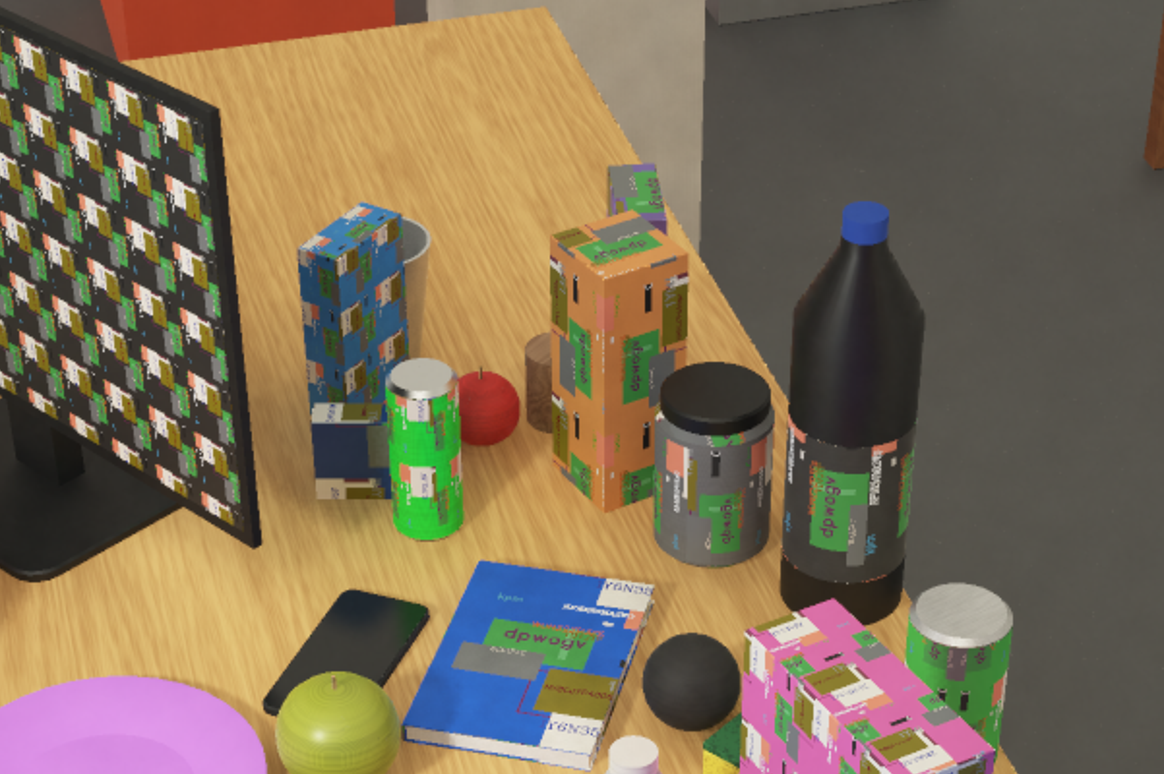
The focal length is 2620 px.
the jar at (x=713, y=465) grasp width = 0.08 m
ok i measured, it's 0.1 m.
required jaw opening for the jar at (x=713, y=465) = 0.1 m
